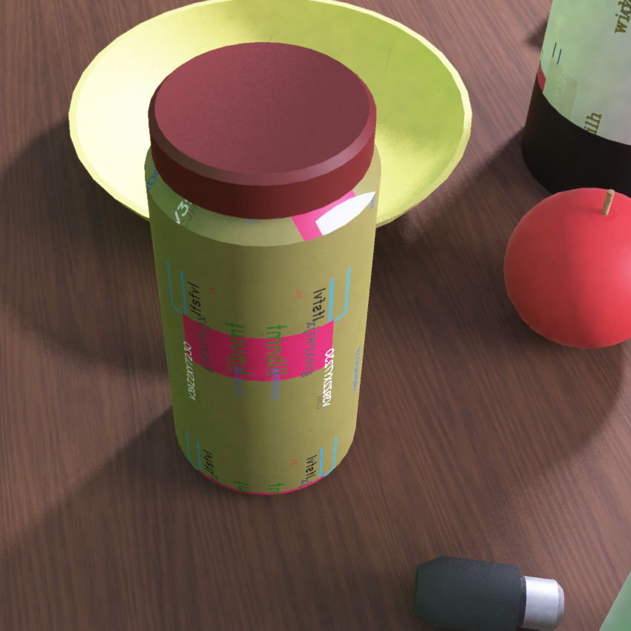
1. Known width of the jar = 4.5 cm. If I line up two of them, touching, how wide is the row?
9 cm.
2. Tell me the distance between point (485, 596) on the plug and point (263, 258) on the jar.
Roughly 9.4 cm.
